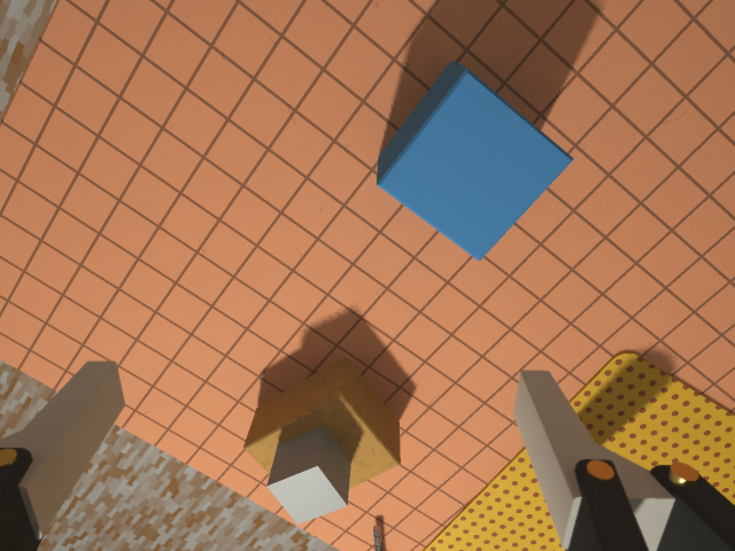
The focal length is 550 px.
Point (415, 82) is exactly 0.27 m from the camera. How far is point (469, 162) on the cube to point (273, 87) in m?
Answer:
Approx. 0.11 m.
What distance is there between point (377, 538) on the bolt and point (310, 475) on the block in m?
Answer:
Approx. 0.138 m.
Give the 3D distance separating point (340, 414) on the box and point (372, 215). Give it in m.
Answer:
Approx. 0.113 m.
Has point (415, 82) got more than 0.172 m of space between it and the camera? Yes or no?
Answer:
Yes.
